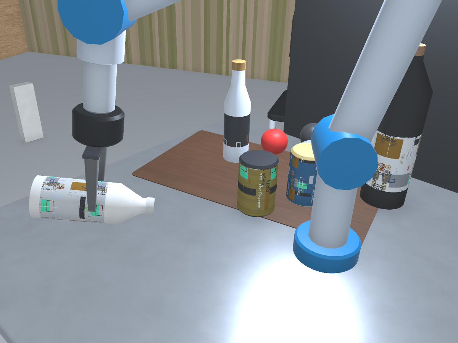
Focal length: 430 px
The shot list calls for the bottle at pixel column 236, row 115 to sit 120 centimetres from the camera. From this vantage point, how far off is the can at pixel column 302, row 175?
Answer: Its depth is about 81.6 centimetres.
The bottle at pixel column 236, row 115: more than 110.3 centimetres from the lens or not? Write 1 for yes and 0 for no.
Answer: 0
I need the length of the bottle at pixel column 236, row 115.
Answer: around 23.6 centimetres
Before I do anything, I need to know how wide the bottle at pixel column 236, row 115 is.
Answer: 5.8 centimetres or so.
